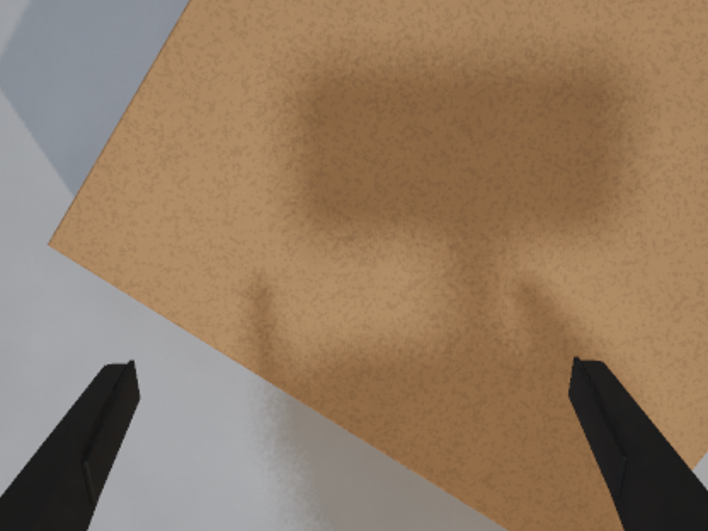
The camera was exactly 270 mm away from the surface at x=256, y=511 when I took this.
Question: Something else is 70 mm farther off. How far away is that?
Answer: Going by the figure you gave, it's 340 mm.

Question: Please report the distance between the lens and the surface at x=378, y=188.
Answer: Depth: 211 mm.

